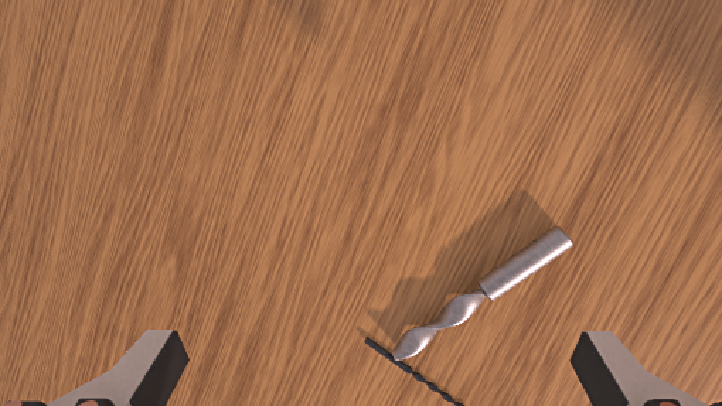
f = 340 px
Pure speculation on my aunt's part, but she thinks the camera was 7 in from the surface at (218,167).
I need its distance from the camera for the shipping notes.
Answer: ~7.4 in
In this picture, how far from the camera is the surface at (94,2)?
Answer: ~7.7 in
